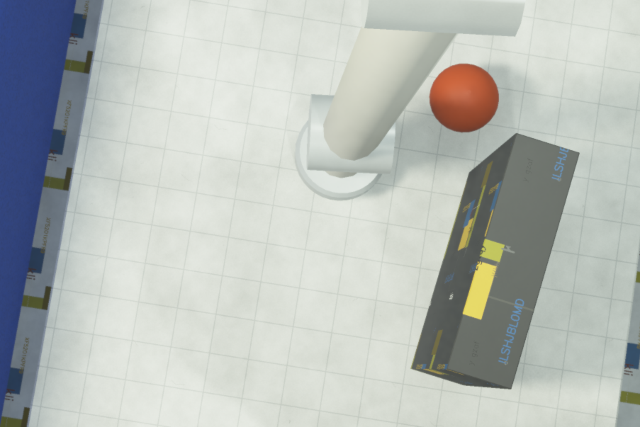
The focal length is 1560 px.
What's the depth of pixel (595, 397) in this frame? about 1.52 m
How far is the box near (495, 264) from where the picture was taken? about 1.26 m
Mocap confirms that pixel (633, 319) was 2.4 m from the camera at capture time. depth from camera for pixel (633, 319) 2.4 m
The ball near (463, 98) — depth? about 1.47 m
